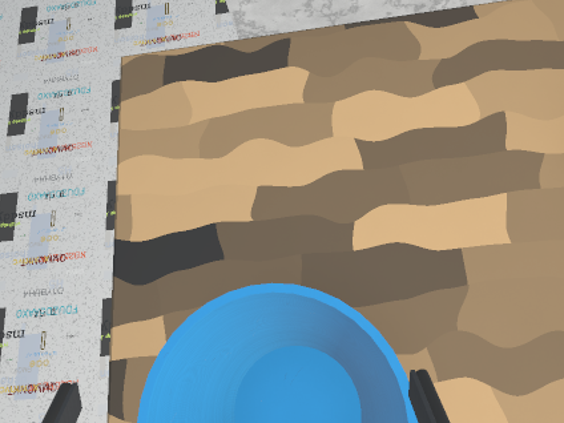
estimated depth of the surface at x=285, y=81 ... 28.5 centimetres
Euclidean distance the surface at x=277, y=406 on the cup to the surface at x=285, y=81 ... 16.2 centimetres
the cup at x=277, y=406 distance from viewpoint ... 23.4 centimetres
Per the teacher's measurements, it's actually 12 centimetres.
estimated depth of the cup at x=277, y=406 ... 12 centimetres
